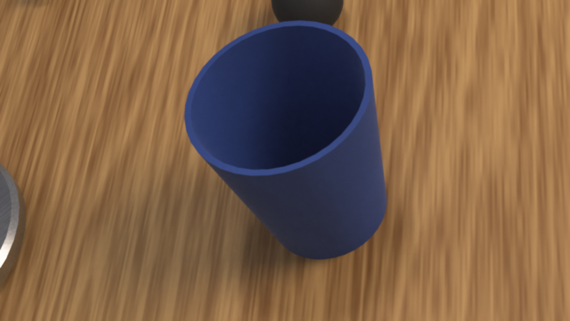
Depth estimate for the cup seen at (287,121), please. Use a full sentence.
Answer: The camera is separated from the cup seen at (287,121) by 535 millimeters.
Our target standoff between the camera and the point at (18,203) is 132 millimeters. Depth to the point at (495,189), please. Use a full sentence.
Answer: The depth of the point at (495,189) is 522 millimeters.
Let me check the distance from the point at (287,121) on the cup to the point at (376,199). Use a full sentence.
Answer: A string stretched from the point at (287,121) on the cup to the point at (376,199) would measure 61 millimeters.
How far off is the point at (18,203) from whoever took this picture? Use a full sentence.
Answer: In camera coordinates, the point at (18,203) has a depth of 587 millimeters.
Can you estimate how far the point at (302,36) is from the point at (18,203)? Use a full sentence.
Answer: From the point at (18,203) to the point at (302,36) it is 192 millimeters.
